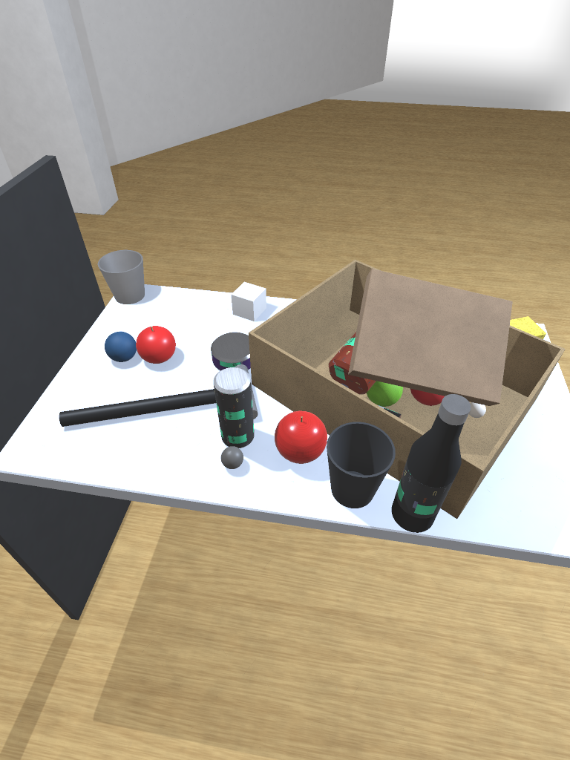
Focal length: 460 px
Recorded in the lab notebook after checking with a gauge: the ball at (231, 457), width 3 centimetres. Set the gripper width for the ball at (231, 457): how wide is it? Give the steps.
Real span = 3.0 cm (given)
Answer: 3.0 cm
